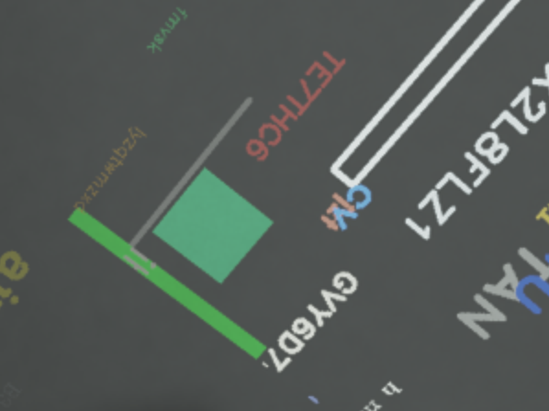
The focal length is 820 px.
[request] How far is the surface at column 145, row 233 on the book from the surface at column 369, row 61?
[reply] Approx. 37 millimeters
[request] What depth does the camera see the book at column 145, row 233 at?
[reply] Approx. 112 millimeters
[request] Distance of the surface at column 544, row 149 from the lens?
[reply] Approx. 119 millimeters
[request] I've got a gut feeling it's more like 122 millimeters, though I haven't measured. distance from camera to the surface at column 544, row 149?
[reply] Approx. 119 millimeters
